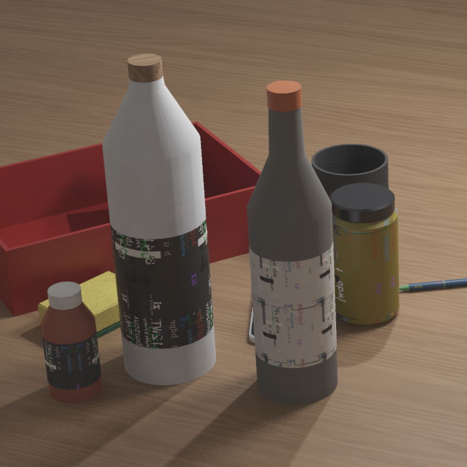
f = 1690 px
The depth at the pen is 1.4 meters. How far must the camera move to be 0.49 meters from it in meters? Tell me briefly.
It works out to 0.91 meters.
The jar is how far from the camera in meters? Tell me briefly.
The jar is at a depth of 1.31 meters.
